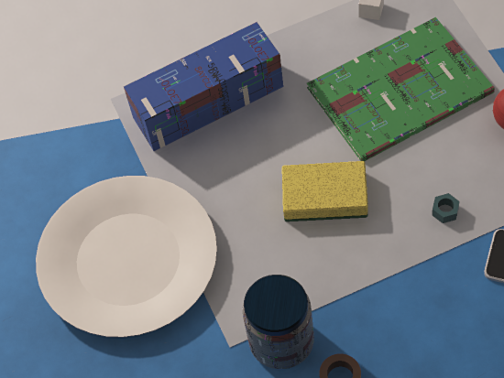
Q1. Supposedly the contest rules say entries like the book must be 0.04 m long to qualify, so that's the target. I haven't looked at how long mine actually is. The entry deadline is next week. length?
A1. Roughly 0.21 m.

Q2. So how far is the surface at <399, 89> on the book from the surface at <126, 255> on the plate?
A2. Roughly 0.44 m.

